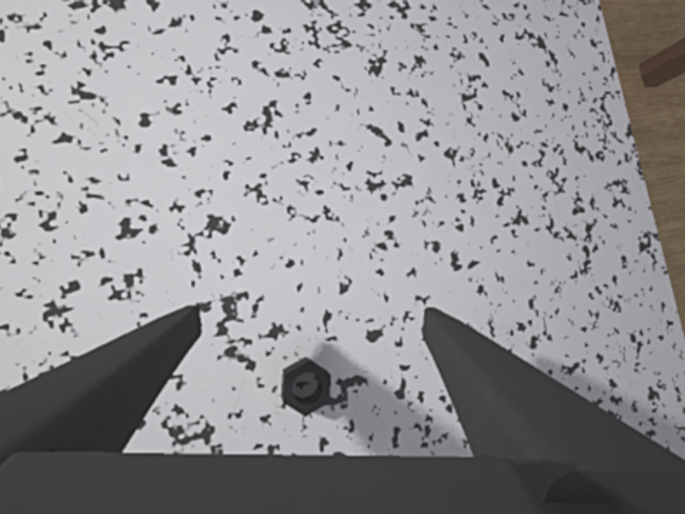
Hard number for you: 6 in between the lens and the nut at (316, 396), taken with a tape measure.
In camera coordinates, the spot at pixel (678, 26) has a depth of 49 in.
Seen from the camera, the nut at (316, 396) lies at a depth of 6 in.
